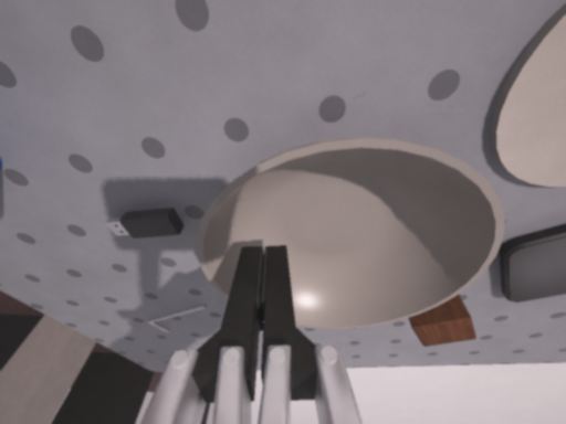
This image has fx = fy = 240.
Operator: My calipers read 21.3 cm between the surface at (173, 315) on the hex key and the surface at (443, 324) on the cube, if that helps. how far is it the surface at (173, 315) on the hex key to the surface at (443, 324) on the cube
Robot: 21.3 cm.
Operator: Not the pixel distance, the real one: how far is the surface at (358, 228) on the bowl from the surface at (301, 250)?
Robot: Approximately 3.7 cm.
